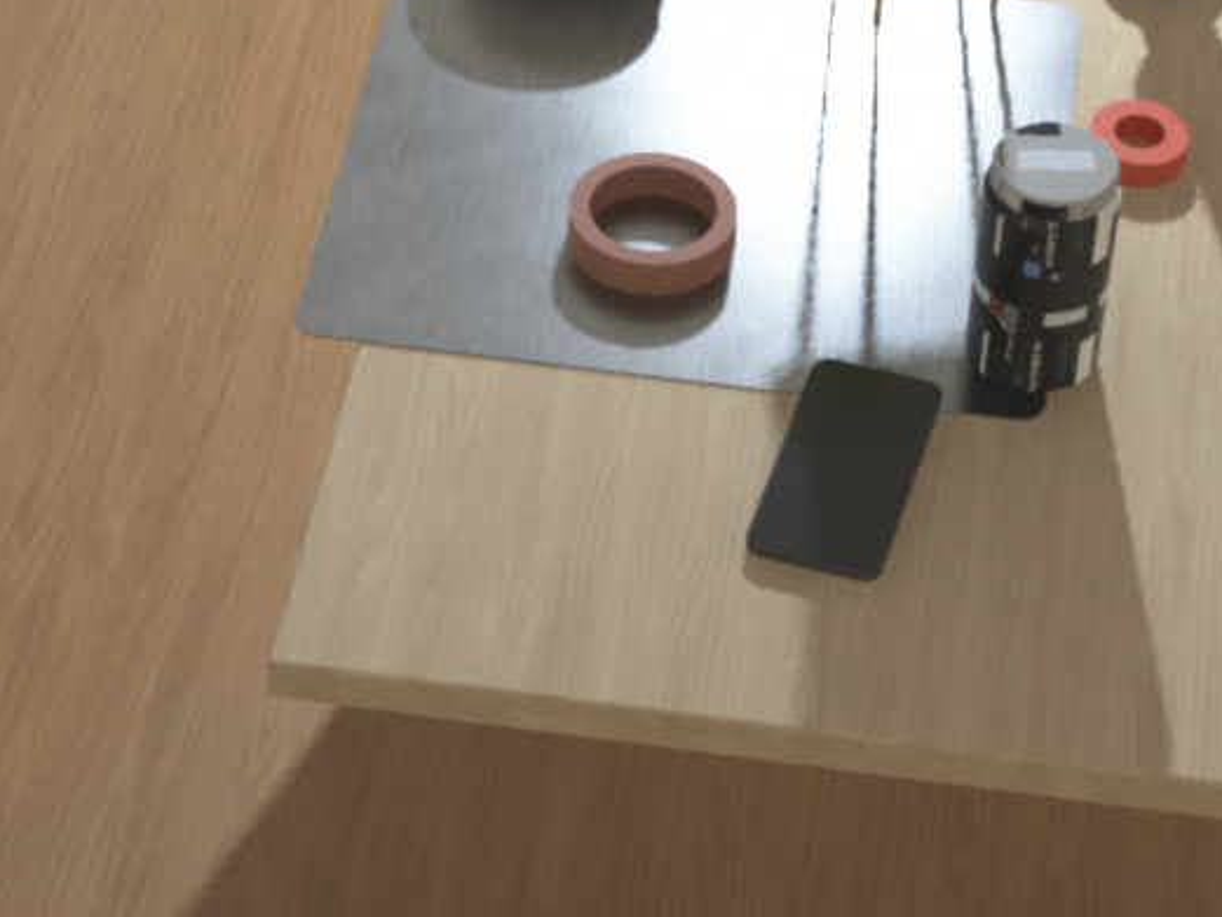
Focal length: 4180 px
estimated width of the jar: 0.07 m
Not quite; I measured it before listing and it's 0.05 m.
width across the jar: 0.05 m
